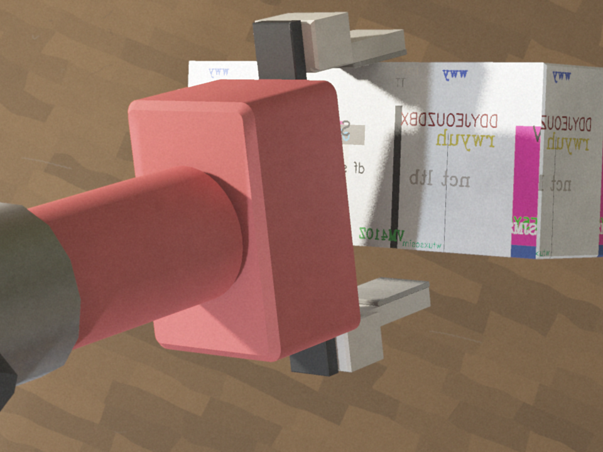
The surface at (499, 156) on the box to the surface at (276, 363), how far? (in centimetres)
99.8 centimetres
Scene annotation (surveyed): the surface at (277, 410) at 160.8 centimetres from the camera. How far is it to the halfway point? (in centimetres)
80.4 centimetres
